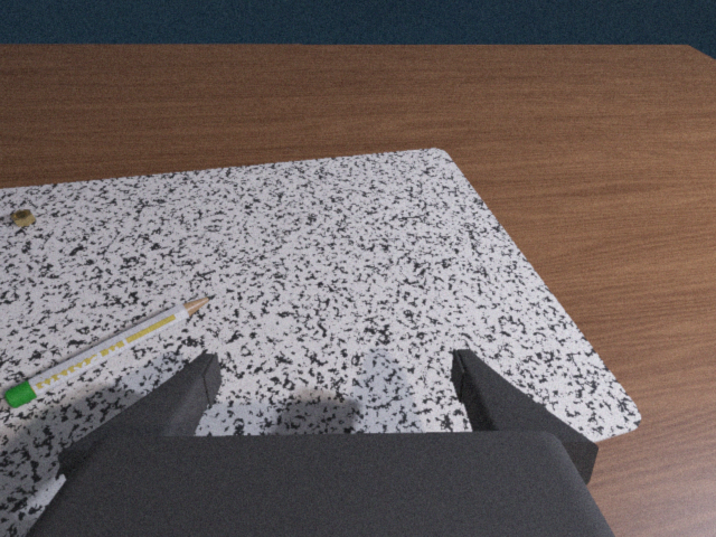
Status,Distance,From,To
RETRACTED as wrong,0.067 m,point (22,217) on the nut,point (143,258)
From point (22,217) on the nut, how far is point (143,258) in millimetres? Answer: 84 millimetres.
